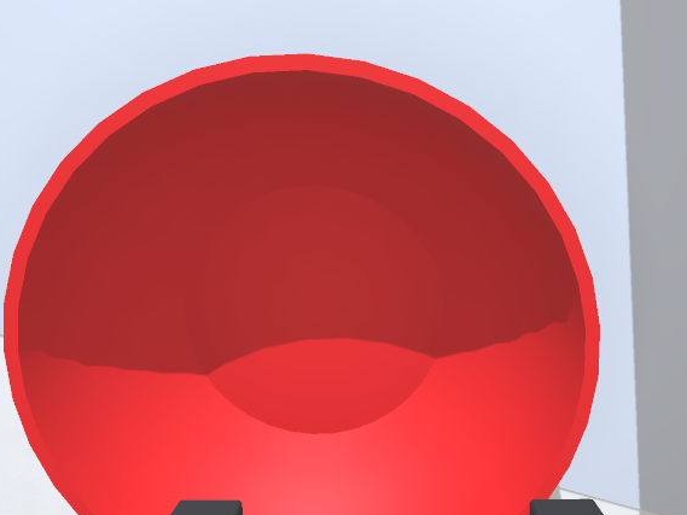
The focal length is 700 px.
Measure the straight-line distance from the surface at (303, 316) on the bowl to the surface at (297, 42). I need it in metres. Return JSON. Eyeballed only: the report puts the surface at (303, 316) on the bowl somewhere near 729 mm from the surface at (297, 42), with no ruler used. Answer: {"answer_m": 0.067}
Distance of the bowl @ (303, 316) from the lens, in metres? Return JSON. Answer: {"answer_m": 0.179}
